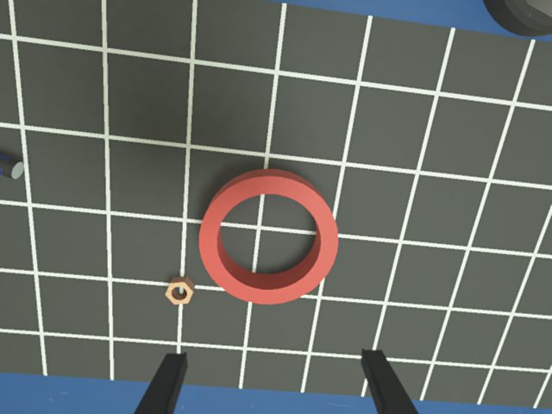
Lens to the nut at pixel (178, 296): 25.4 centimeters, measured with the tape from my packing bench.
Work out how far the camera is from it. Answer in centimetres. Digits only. 25.4
